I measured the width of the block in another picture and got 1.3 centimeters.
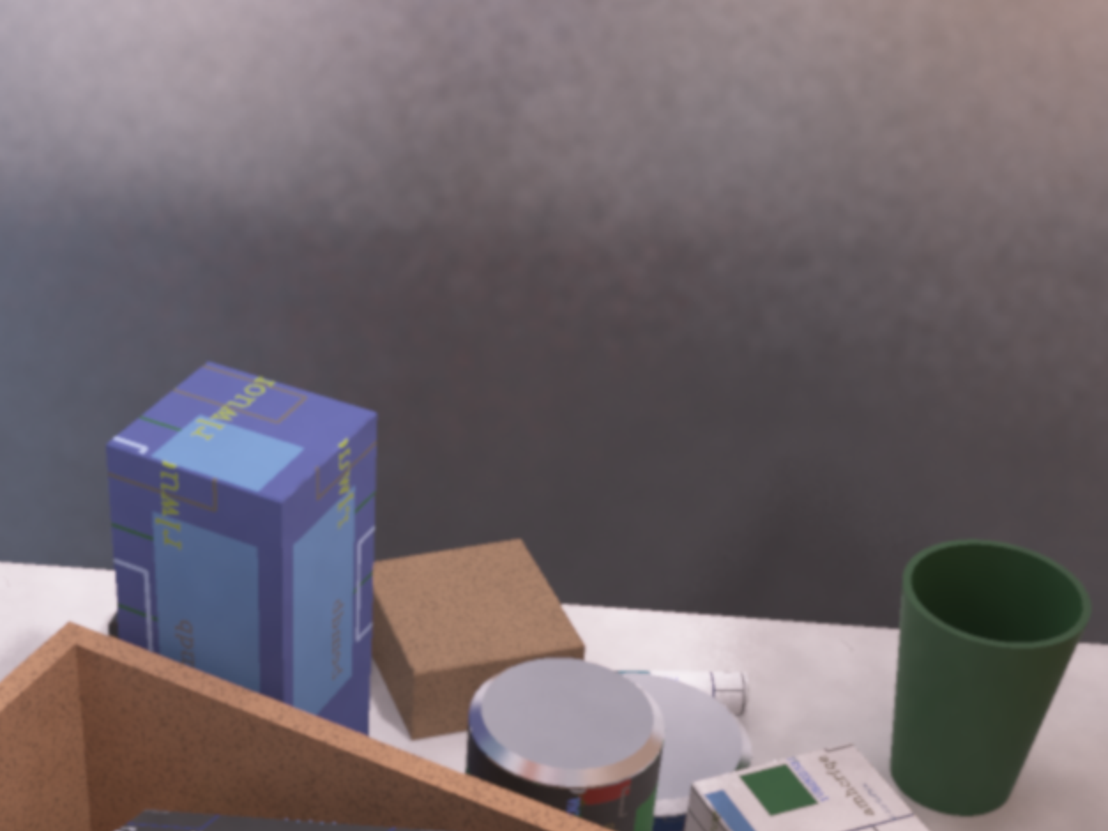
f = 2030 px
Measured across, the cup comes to 6 centimeters.
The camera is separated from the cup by 77.1 centimeters.
